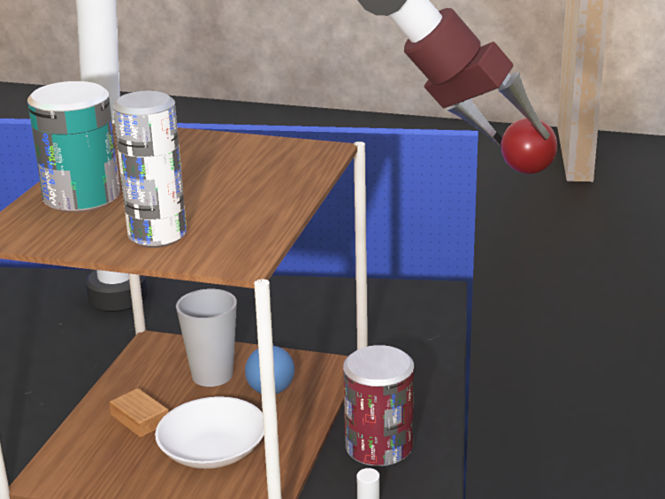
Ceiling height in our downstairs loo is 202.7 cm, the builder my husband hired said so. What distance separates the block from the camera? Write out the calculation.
Physical size ~ 4.1 cm
Edges: (125, 426), (147, 396)
Apparent size = sqrt((147 - 125)**2 + (426 - 396)**2) = 37 px
Focal length ~ 1120 px
Depth = focal length * physical size / apparent size = 1120 * 4.1 / 37 = 124.1 cm
